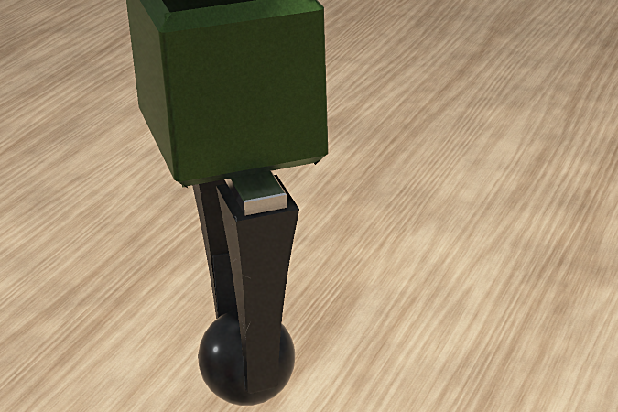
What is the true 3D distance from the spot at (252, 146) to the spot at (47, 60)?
They're about 87.4 centimetres apart.
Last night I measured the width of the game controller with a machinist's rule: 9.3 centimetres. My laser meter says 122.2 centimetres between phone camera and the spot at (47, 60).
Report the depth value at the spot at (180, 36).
It's 37 centimetres away.
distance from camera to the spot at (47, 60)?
122.2 centimetres from the camera.
